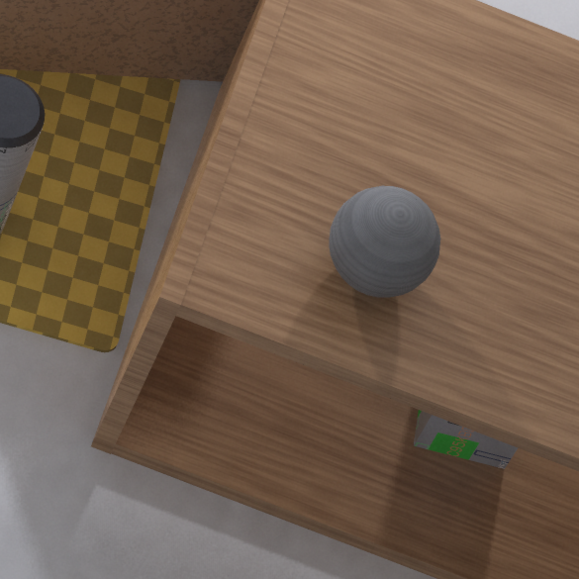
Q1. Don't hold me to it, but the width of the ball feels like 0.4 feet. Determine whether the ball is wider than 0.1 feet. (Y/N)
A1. Y

